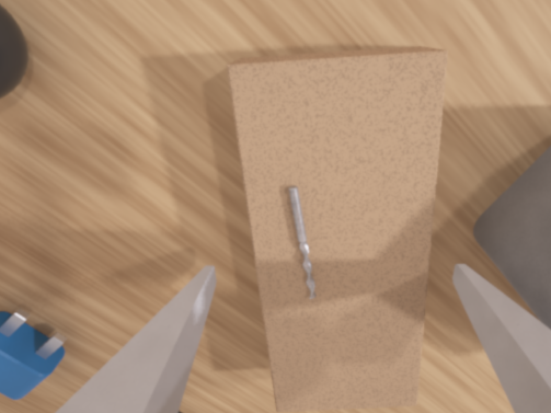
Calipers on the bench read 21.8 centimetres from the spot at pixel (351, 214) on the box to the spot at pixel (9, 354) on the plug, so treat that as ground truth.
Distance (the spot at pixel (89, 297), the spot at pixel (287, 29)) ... 19.6 centimetres.
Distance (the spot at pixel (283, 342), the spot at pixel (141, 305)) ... 9.7 centimetres.
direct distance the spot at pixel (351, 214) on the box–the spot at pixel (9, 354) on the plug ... 21.8 centimetres.
